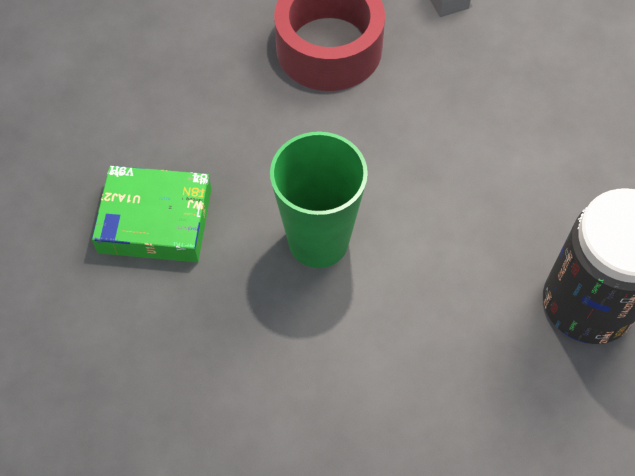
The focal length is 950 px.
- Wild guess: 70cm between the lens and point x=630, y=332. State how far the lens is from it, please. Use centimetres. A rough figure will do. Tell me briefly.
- Close to 79cm.
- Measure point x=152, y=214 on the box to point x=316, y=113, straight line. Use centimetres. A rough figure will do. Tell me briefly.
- Looks like 19cm.
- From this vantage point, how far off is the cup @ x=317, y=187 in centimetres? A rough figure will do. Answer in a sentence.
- The camera is 80cm from the cup @ x=317, y=187.
